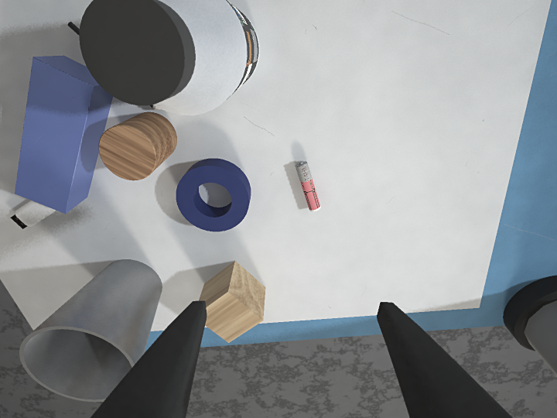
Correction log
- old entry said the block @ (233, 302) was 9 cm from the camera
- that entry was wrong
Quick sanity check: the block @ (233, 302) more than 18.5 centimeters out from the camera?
yes
